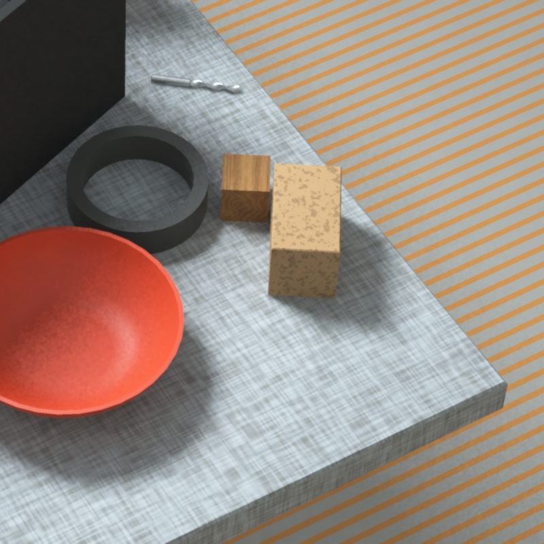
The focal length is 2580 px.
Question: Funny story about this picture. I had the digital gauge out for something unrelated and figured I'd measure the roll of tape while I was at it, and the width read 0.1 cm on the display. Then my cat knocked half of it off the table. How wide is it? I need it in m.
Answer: I think there's been a mix-up: it looks like 0.1 m, not 0.1 cm.

